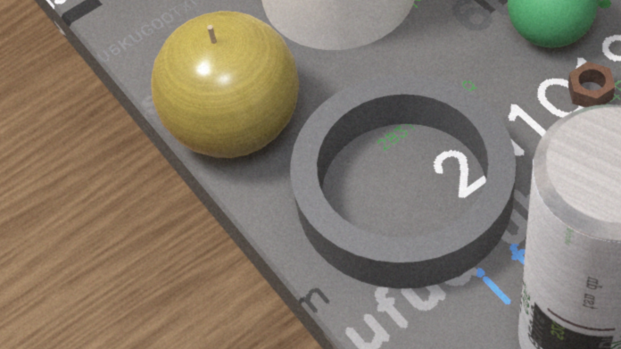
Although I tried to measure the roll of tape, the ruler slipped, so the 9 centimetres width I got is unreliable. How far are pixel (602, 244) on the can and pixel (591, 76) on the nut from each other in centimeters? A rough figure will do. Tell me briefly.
roughly 20 centimetres
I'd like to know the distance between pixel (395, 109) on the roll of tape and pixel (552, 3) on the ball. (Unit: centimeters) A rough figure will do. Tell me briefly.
~9 centimetres
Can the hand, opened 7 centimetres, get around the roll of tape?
no
